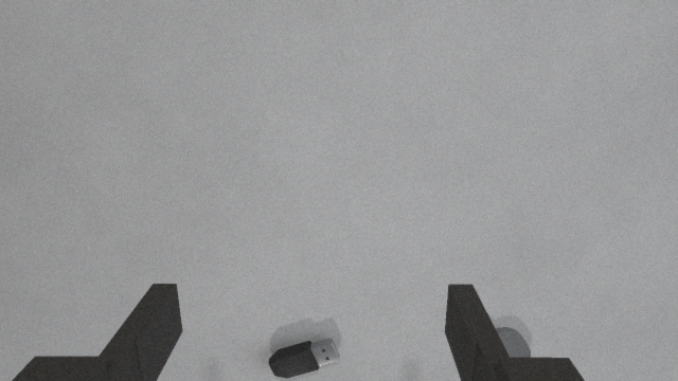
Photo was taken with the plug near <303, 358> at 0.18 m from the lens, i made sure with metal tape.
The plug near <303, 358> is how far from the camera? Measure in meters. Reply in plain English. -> The range from the camera to the plug near <303, 358> is 0.18 m.
